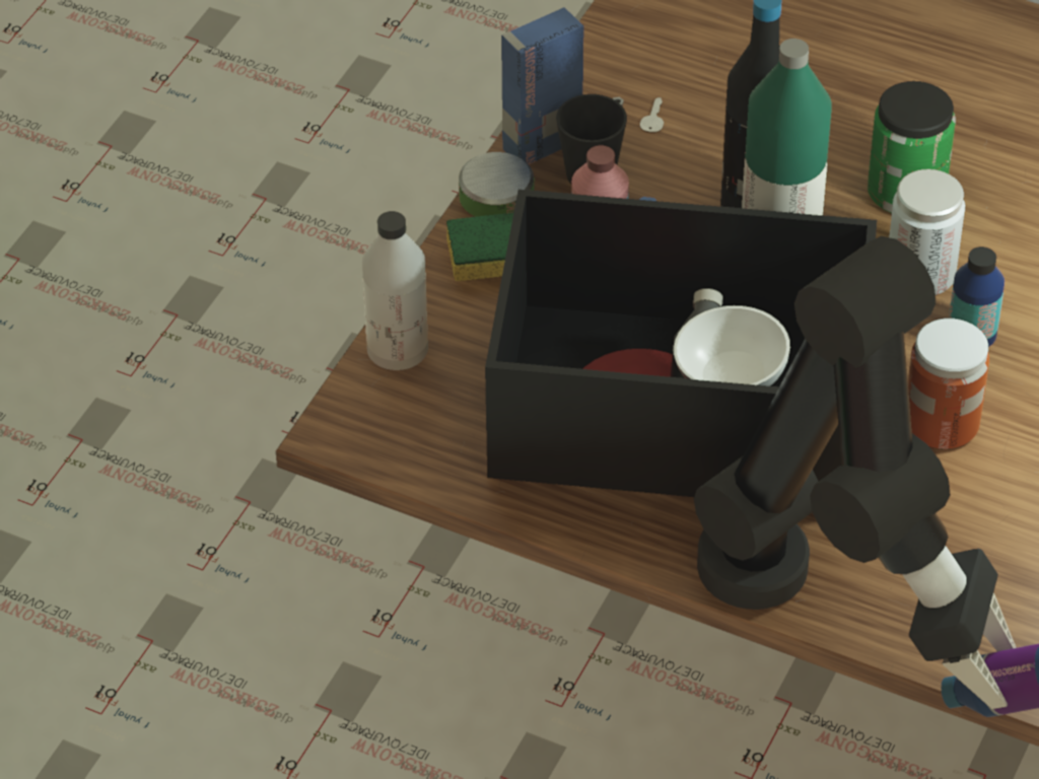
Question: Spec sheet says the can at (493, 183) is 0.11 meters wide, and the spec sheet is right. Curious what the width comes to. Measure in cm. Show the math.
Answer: Physical size = 11.0 cm, as given
So the width is 11.0 cm.
